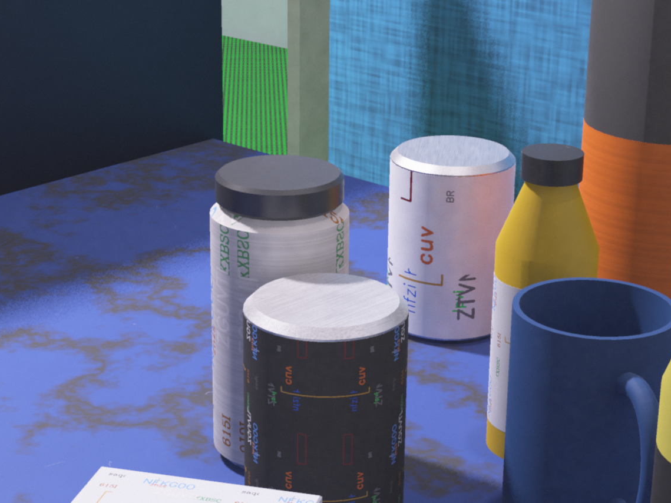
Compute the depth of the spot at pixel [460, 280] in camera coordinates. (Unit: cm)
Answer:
91.5 centimeters
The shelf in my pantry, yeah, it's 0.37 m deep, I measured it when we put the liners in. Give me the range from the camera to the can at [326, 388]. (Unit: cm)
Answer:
67.5 centimeters
